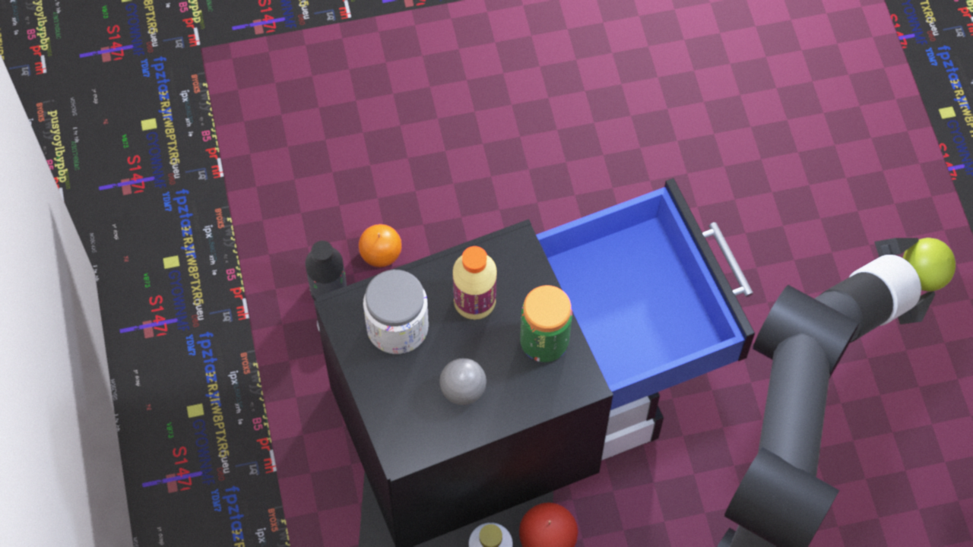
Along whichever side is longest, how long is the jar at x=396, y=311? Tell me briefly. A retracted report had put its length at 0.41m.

close to 0.11m

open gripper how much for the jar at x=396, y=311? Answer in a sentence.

I'd estimate 0.08m.

